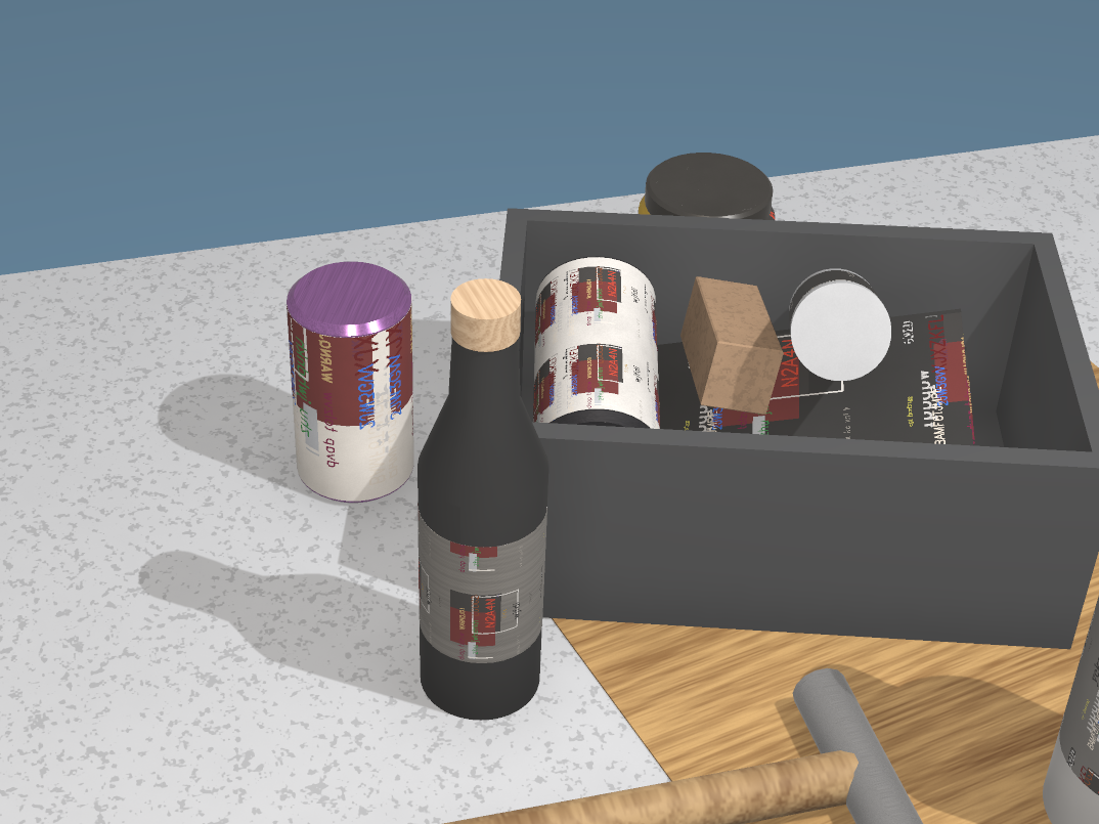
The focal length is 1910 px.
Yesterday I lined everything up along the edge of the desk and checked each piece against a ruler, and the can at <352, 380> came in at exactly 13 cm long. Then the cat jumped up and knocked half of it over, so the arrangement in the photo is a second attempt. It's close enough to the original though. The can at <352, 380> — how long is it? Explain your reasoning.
True size = 13.0 cm (as stated)
No estimate is needed, so the answer is 13.0 cm.
